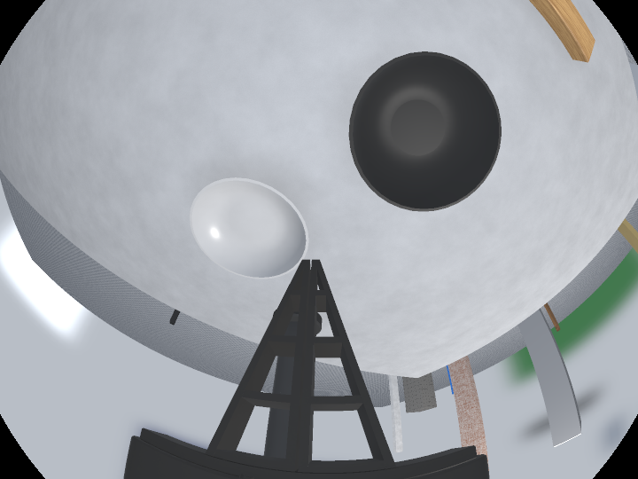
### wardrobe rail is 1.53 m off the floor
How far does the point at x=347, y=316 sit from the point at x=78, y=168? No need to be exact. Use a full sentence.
Measured point to point, the point at x=78, y=168 and the point at x=347, y=316 are 0.54 m apart.

